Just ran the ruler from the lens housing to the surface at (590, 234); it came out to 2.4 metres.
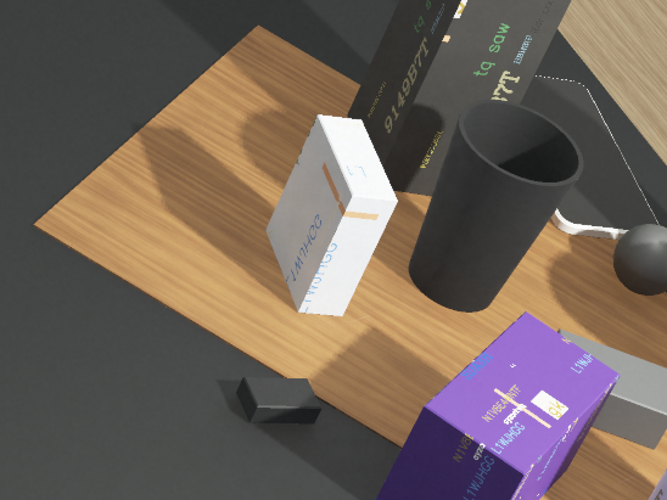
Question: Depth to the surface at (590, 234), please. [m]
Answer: 2.4

